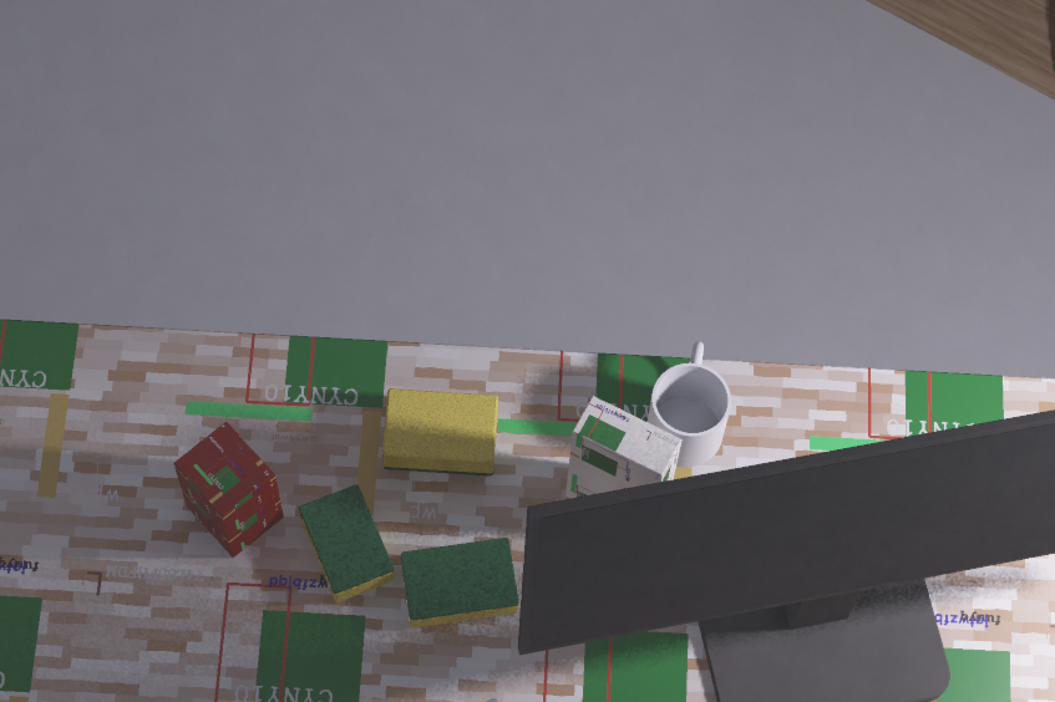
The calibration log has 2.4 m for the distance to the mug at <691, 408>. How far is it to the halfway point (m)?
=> 1.2 m
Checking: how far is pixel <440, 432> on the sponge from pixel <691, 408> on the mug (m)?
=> 0.25 m
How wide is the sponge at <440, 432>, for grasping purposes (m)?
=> 0.1 m
